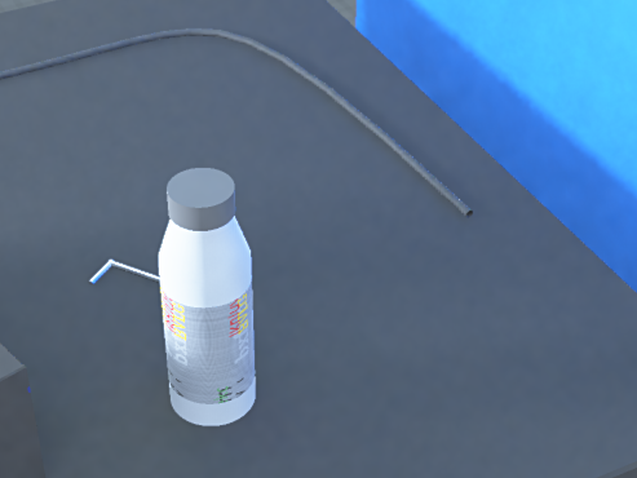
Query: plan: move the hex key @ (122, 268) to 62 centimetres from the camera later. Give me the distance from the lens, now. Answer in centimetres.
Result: 75.9
